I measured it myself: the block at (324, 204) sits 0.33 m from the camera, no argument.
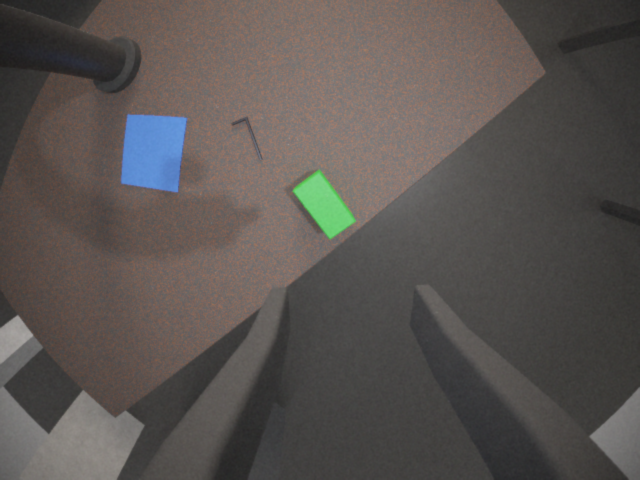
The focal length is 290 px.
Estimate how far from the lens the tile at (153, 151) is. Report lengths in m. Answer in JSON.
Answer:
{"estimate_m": 0.345}
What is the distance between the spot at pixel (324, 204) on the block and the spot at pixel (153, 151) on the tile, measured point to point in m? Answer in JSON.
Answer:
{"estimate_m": 0.249}
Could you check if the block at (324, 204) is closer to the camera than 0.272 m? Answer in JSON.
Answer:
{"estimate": false}
